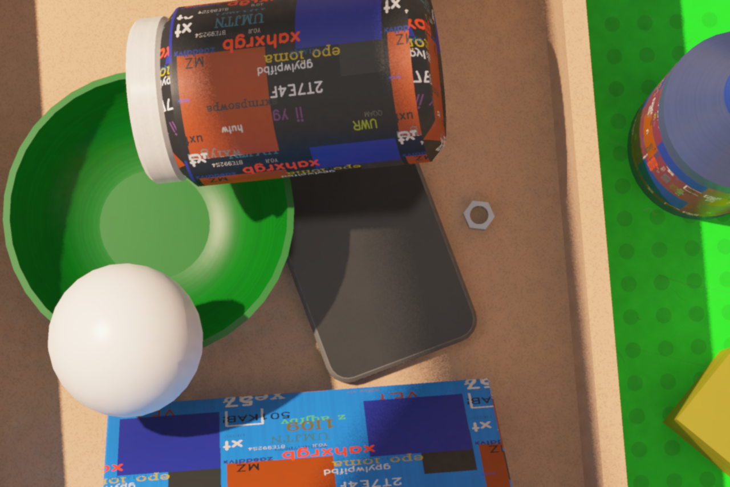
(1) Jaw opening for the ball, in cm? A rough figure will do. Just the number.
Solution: 7
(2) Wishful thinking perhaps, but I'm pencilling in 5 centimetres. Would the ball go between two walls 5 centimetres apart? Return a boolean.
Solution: False
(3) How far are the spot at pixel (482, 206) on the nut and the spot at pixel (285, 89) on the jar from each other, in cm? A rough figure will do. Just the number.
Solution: 16
